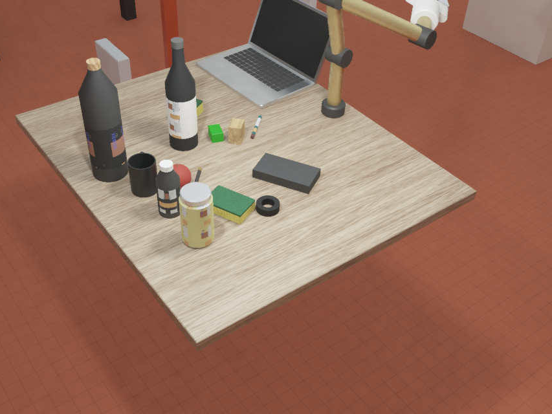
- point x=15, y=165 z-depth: 3.1 m
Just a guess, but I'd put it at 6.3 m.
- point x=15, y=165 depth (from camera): 3.1 m
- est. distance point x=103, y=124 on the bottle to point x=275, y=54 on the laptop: 0.8 m
